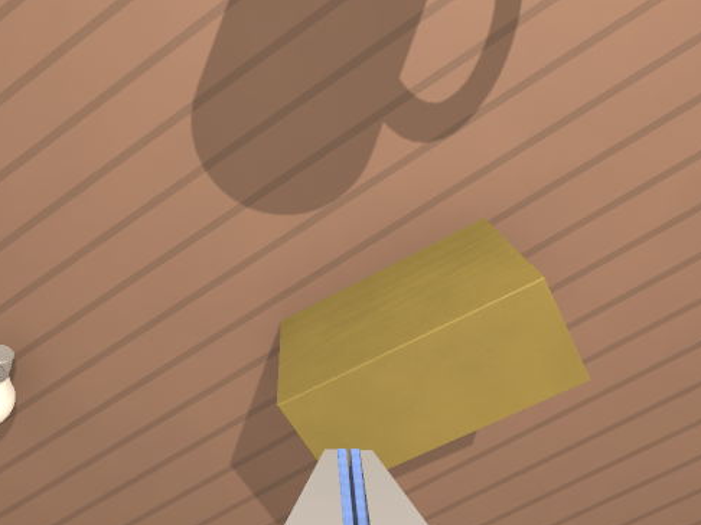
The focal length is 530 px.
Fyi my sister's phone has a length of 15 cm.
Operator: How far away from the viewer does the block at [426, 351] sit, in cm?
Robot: 20.1 cm.
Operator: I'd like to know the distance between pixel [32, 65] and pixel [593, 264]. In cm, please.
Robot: 27 cm.
